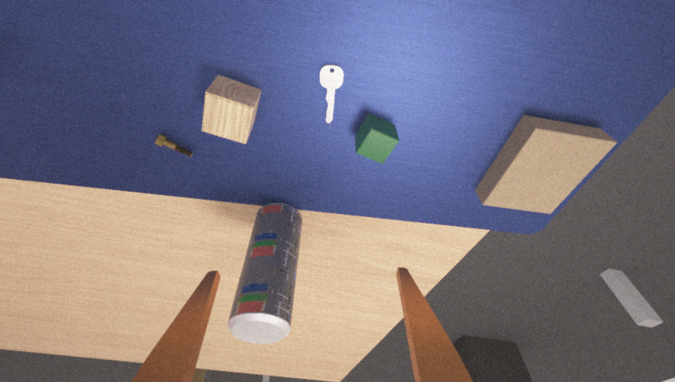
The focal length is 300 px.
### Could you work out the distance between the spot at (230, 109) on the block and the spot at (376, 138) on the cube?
Approx. 11.7 centimetres

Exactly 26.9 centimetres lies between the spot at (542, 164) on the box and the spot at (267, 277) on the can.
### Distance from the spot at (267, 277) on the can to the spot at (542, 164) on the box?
26.9 centimetres

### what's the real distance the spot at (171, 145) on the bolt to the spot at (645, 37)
Approx. 39.8 centimetres

